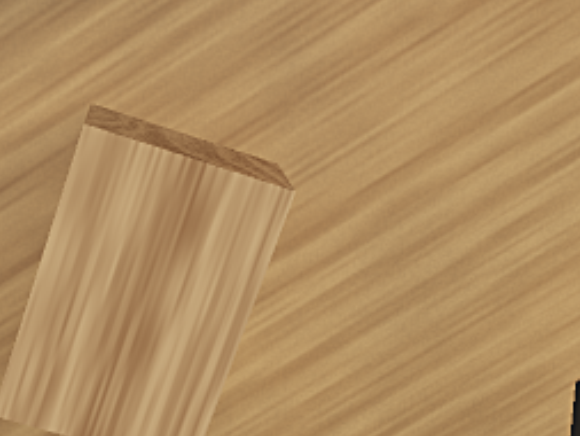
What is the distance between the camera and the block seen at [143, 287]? 181 mm
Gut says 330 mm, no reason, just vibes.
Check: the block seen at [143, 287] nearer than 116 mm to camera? no
